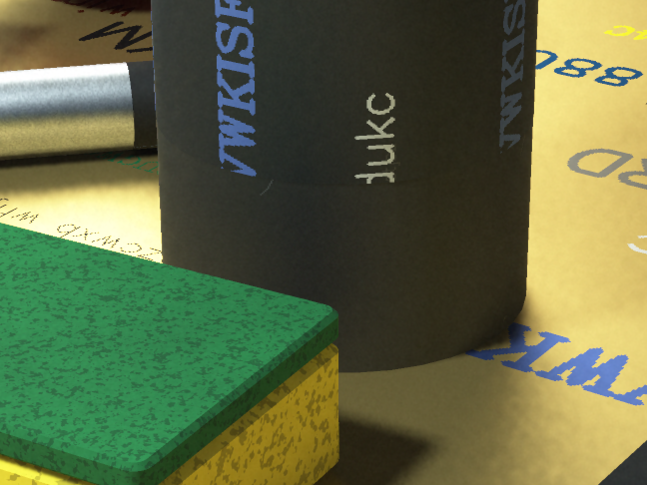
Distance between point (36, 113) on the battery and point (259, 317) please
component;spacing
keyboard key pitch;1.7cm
15.3cm.
